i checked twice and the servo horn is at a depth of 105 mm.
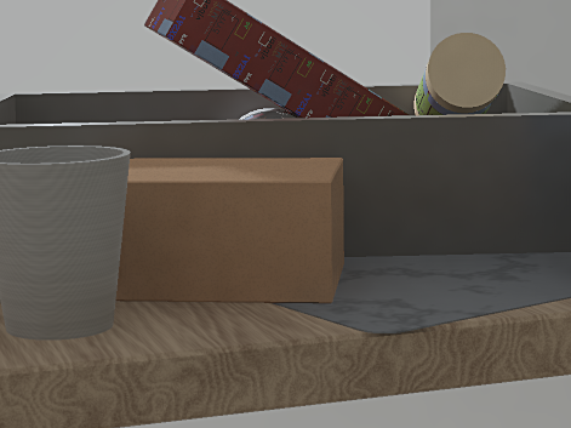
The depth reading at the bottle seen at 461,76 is 820 mm.
